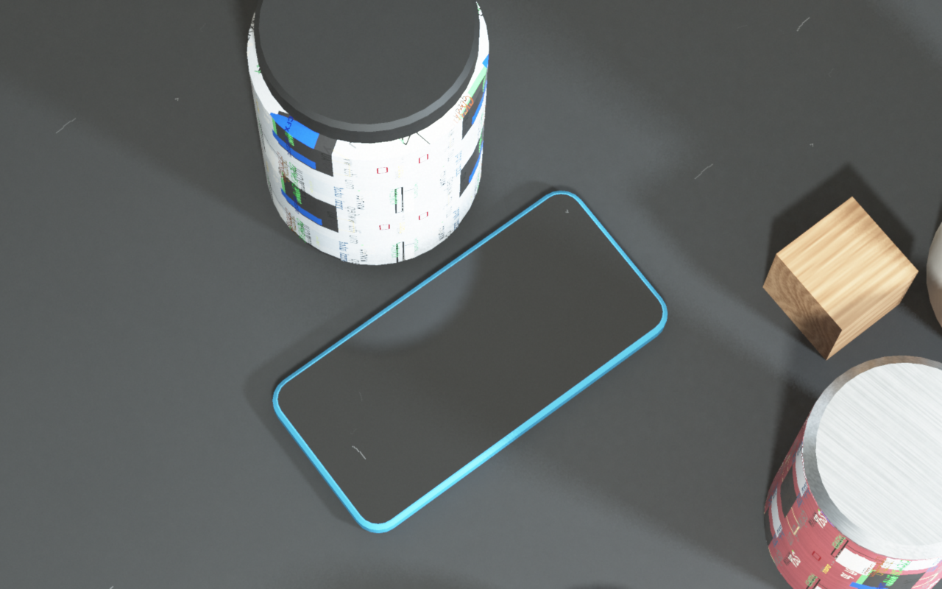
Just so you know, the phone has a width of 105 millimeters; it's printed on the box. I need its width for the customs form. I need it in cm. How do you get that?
Physical span ≈ 10.5 cm (as stated)
No estimate is needed, so the answer is 10.5 cm.
